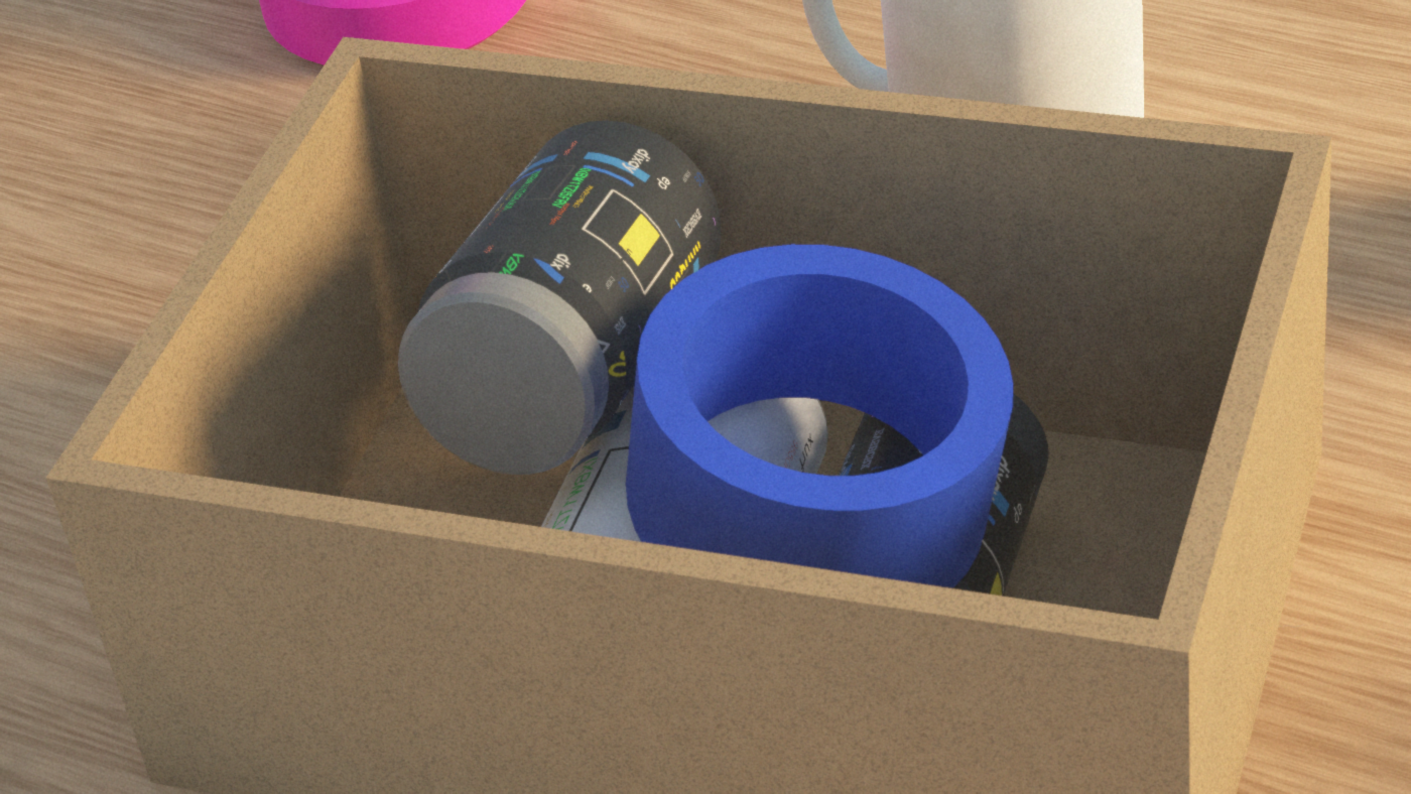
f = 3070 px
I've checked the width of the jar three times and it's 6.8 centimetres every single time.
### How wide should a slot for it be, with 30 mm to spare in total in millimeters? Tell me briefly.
Going by the figure you gave, it's 98 mm.

